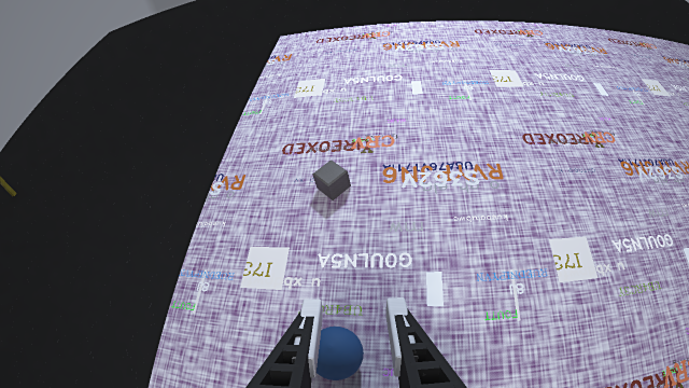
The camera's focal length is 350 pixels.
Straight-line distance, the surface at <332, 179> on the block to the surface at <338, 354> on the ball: 17 cm.
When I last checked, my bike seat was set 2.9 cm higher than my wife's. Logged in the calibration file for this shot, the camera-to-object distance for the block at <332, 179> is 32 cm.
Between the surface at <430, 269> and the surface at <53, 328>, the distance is 180 cm.
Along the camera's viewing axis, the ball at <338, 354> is 21 cm out.
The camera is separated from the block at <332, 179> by 32 cm.
